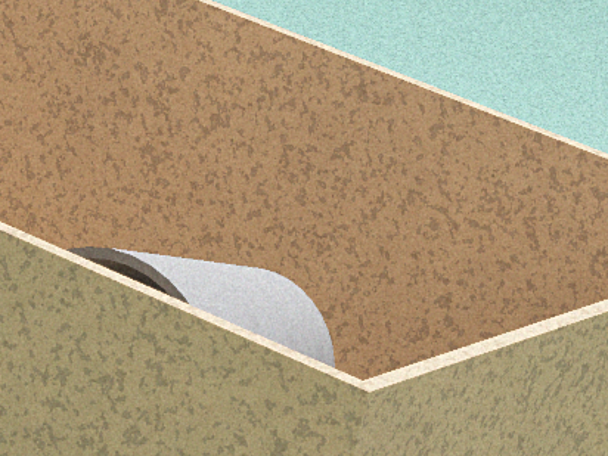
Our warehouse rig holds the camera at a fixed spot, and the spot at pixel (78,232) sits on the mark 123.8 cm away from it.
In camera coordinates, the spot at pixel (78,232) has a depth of 123.8 cm.
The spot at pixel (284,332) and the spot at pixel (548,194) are 17.5 cm apart.
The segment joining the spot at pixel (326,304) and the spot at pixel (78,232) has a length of 10 cm.
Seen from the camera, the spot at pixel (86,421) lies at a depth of 92.7 cm.
